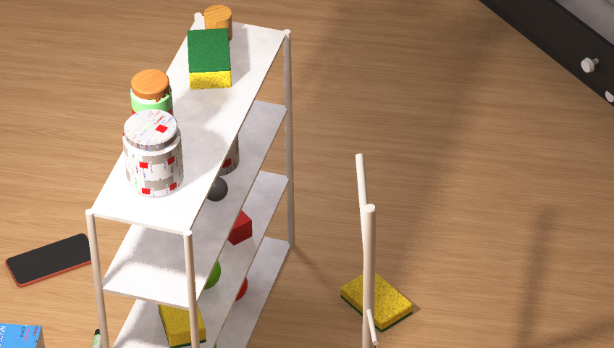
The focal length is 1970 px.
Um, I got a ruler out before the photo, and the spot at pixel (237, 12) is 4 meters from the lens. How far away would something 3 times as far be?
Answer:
12 meters
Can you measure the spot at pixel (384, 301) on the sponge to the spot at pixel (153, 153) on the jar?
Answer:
~0.69 meters
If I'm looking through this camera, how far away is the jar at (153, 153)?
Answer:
~2.84 meters
